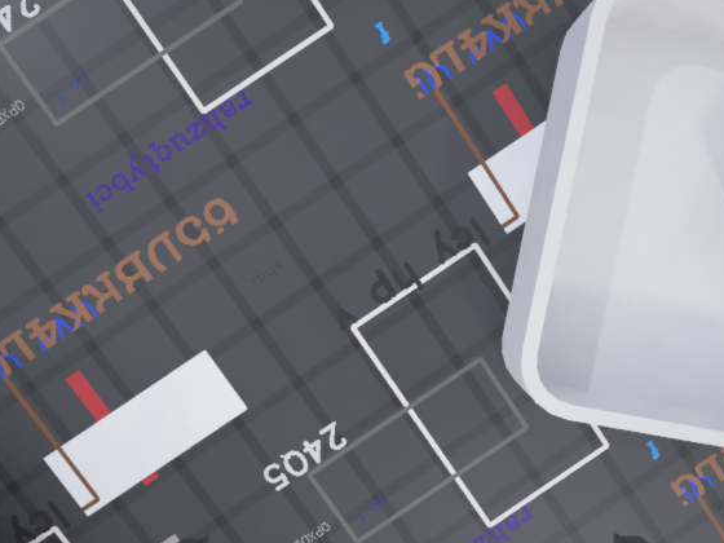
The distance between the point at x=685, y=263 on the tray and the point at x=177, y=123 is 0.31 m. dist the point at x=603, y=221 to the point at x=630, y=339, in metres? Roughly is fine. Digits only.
0.07
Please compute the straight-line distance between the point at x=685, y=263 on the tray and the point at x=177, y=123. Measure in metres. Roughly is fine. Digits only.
0.31
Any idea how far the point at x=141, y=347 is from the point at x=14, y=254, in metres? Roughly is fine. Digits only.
0.09
